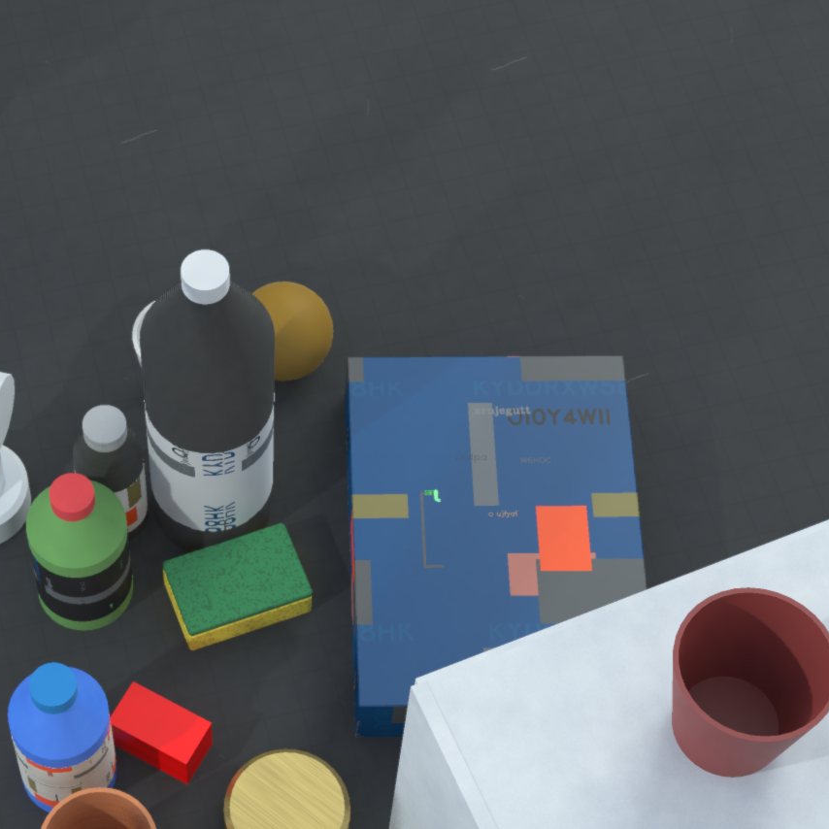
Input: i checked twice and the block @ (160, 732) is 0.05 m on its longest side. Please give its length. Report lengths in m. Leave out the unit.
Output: 0.05
